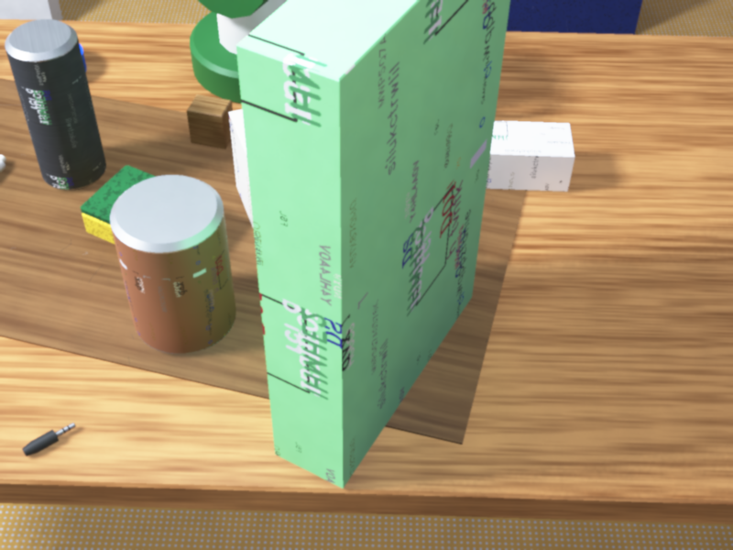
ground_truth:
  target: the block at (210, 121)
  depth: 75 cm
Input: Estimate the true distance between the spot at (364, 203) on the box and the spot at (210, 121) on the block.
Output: 34.6 cm
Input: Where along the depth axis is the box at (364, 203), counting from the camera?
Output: 43.4 cm
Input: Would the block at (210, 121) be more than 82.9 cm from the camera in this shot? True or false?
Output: false
